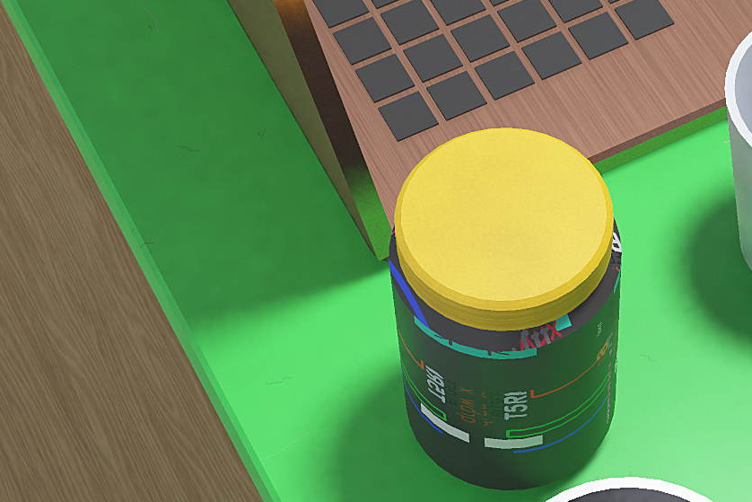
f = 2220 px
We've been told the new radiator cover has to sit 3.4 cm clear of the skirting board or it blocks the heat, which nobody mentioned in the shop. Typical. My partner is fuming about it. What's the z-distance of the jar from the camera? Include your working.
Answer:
Actual size ~ 6.6 cm
Endpoints: (394, 314), (619, 303)
Apparent size = sqrt((619 - 394)**2 + (314 - 303)**2) = 225 px
Distance from the camera = focal length * actual size / apparent size = 2220 * 6.6 / 225 = 65.1 cm
